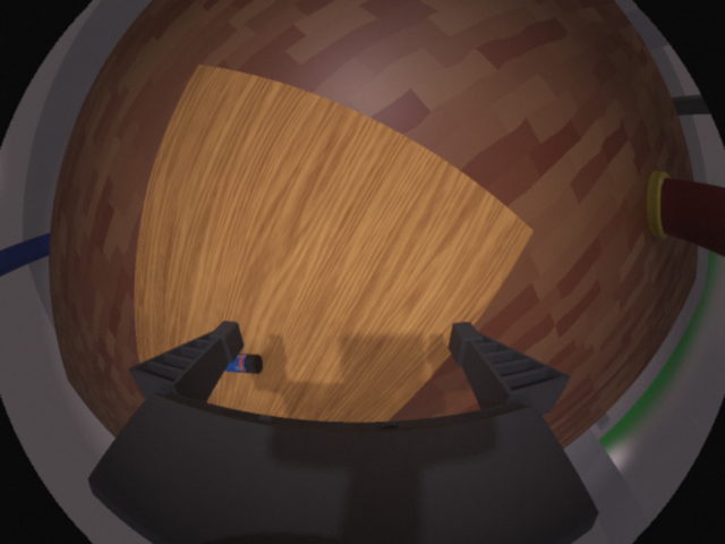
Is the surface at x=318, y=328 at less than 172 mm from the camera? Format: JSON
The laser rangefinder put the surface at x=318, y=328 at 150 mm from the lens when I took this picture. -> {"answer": true}
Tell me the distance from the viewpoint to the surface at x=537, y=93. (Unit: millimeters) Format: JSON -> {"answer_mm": 97}
